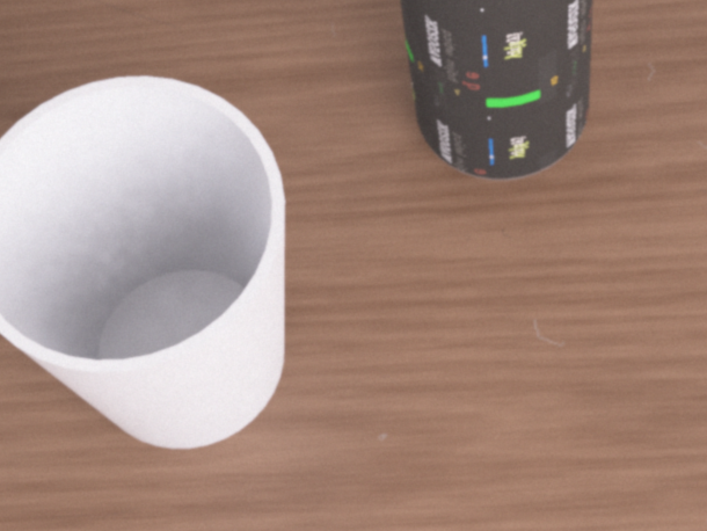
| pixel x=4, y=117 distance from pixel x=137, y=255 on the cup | 8 cm. |
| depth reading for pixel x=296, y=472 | 51 cm. |
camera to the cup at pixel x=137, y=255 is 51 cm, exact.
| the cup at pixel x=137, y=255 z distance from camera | 51 cm. |
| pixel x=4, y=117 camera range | 55.5 cm. |
